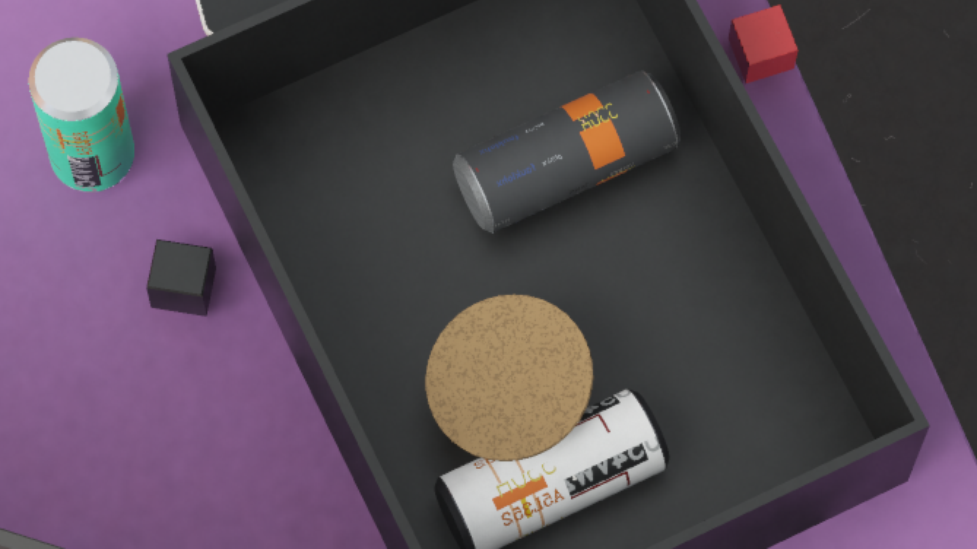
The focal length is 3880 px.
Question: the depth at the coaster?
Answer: 2.3 m

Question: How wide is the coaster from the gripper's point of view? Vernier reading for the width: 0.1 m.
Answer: 0.1 m

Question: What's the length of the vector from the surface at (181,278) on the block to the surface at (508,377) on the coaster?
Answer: 0.21 m

